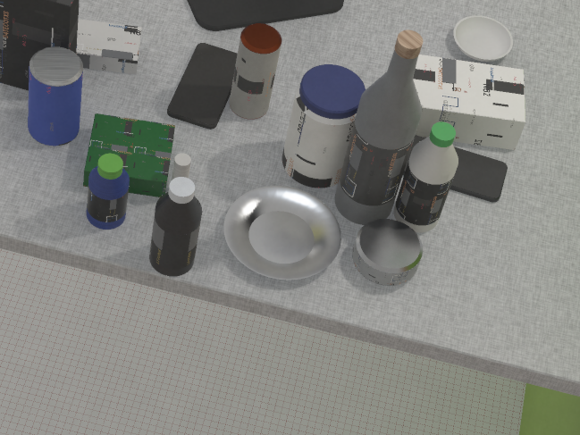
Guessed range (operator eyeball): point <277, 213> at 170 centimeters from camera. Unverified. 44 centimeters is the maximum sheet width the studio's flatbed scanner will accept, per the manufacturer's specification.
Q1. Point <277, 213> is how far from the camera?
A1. approx. 210 centimeters

